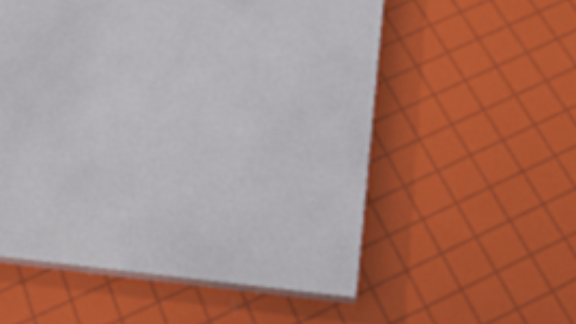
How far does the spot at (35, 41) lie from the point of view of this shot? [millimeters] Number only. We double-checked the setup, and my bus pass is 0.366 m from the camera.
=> 226
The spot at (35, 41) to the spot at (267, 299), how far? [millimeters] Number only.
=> 95
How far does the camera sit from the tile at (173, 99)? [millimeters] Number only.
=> 217
